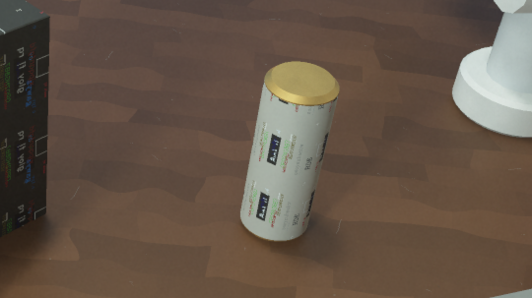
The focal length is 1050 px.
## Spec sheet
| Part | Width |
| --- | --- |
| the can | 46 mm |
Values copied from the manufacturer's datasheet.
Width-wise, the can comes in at 46 mm.
